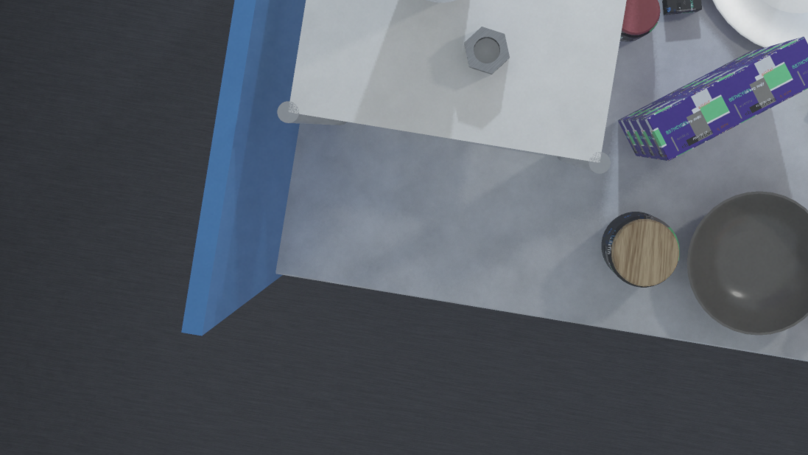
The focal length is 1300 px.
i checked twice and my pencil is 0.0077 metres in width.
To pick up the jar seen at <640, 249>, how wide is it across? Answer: around 0.1 metres
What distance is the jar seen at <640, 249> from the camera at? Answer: around 1.59 metres
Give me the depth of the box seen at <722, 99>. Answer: around 1.41 metres
